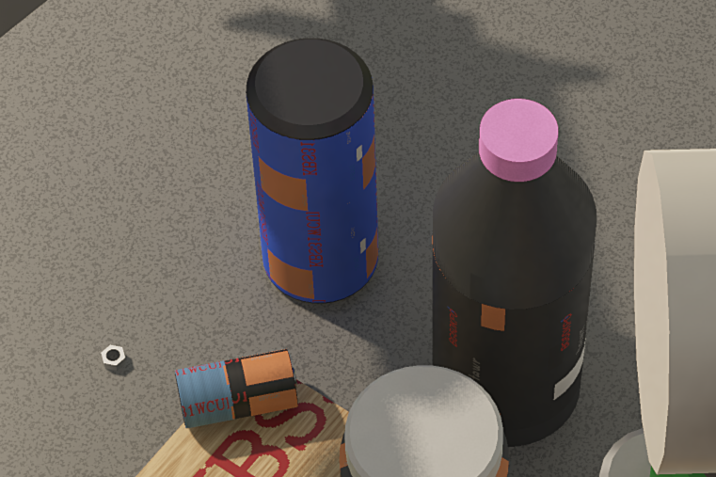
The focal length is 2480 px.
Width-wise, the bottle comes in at 6.5 cm.
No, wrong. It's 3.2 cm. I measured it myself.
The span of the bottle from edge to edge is 3.2 cm.
